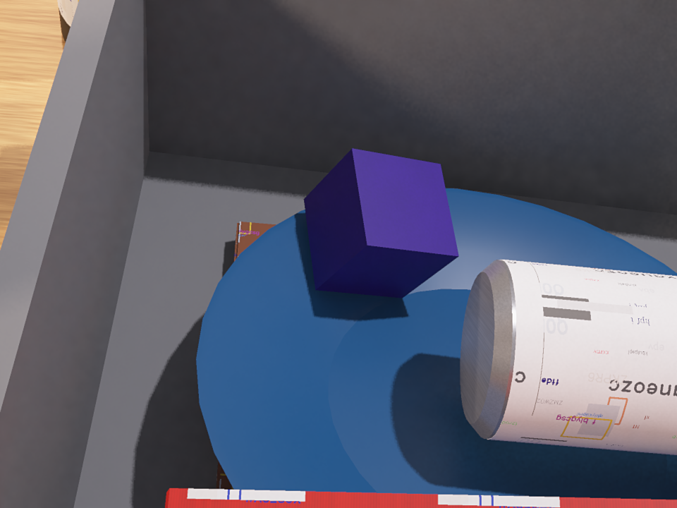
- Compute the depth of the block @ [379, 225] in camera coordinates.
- 30.6 cm.
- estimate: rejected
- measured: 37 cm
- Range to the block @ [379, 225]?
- 37 cm.
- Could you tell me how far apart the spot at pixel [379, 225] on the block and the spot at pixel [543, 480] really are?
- 11.4 cm.
